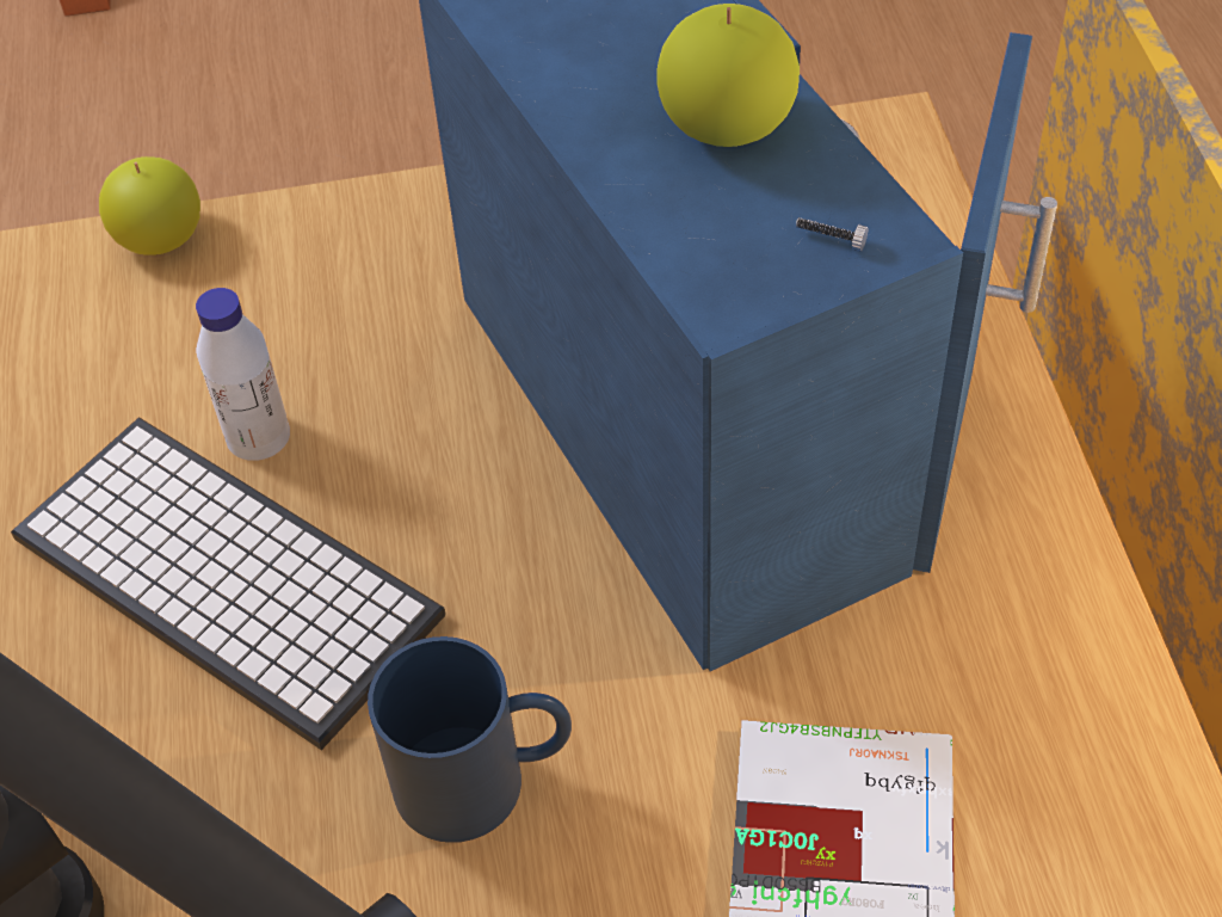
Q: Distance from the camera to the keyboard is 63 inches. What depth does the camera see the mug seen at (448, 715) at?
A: About 59.1 inches.
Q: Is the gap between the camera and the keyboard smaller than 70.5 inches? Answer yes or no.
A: Yes.
